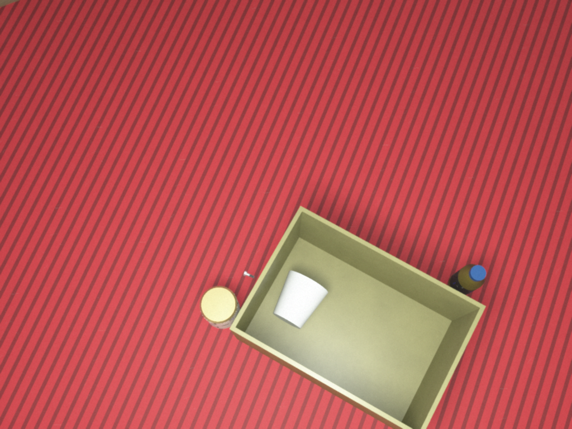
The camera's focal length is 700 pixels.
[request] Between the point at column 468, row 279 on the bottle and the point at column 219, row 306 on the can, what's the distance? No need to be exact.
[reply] 0.5 meters.
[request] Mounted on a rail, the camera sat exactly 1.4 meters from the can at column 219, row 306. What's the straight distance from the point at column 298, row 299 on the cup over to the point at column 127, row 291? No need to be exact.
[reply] 0.4 meters.
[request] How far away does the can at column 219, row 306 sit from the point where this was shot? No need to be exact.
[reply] 1.4 meters.
